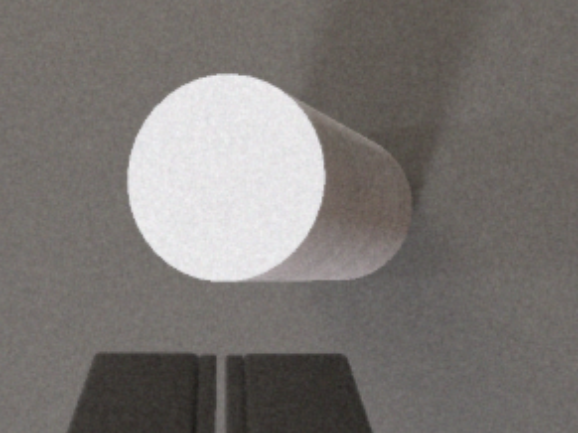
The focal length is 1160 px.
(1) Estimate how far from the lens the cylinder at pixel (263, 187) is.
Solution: Roughly 163 mm.
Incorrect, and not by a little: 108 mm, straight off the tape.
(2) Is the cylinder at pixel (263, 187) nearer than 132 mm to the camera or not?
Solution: Yes.
